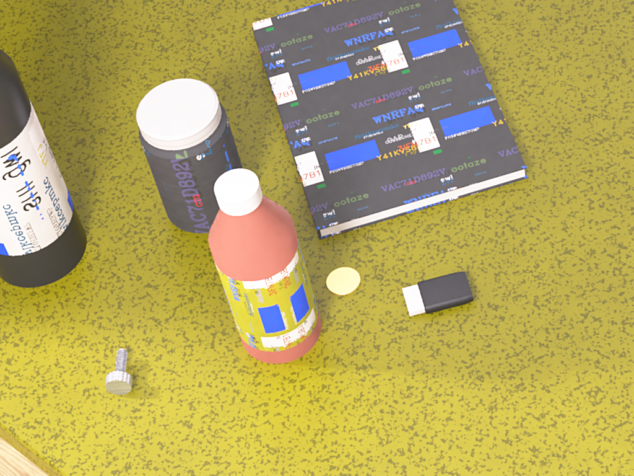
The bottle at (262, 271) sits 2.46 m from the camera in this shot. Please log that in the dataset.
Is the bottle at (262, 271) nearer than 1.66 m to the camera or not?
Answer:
No
